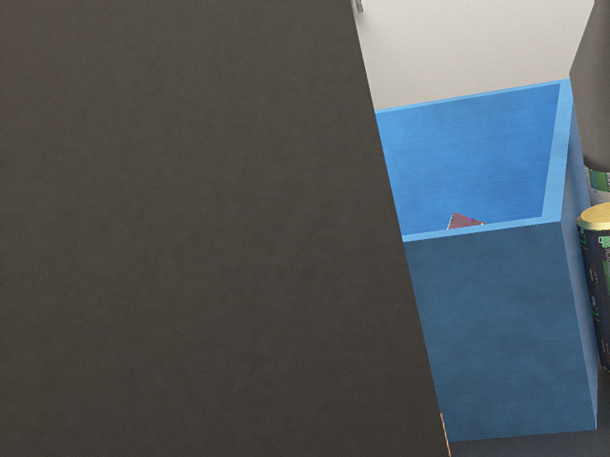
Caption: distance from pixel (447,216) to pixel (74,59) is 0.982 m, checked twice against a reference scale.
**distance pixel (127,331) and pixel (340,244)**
0.135 m

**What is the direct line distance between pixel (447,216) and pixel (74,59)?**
0.982 m

